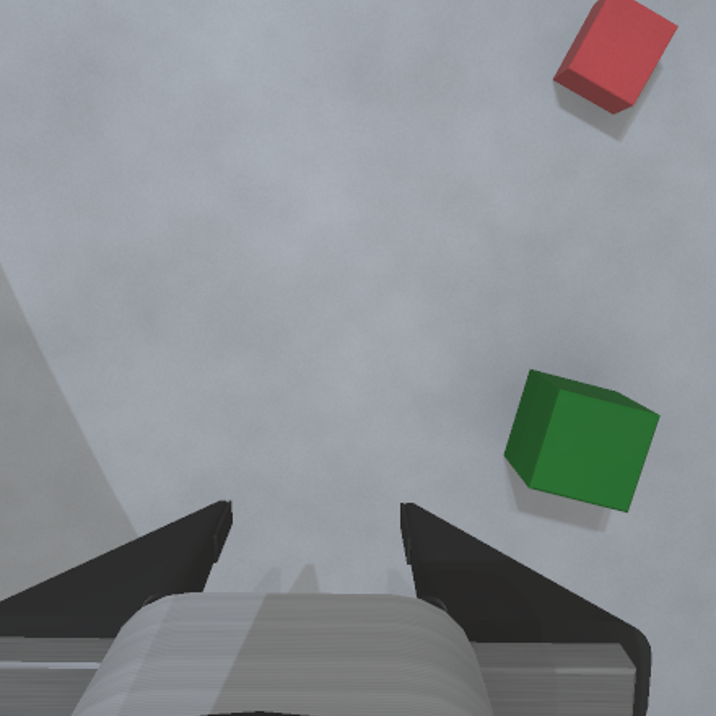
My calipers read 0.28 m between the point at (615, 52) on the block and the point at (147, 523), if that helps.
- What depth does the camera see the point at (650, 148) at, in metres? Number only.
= 0.272
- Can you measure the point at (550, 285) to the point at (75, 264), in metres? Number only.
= 0.206
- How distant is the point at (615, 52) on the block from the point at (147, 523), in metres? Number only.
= 0.28
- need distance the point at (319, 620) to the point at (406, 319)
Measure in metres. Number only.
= 0.199
